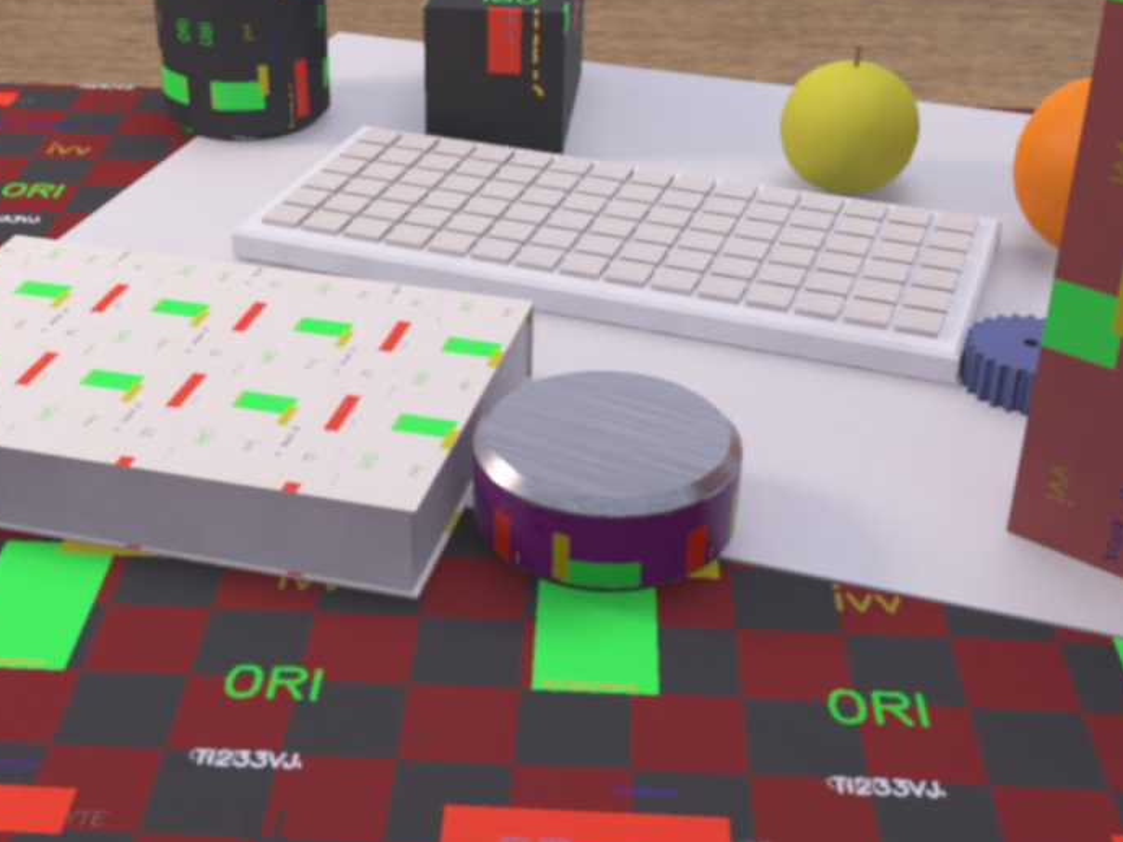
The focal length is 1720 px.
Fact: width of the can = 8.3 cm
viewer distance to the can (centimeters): 52.3
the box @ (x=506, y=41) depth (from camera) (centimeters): 80.5
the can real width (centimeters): 8.3
